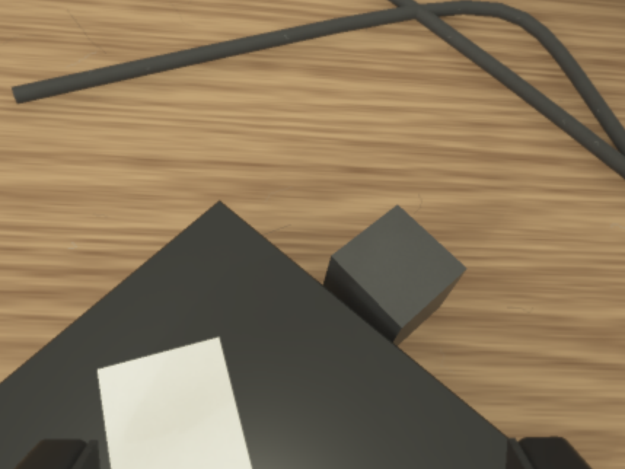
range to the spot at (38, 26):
221 mm
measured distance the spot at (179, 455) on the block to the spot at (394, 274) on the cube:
68 mm
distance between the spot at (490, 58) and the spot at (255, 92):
92 mm
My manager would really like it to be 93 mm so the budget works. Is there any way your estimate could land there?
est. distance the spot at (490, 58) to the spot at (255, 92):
92 mm
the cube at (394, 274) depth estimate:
155 mm
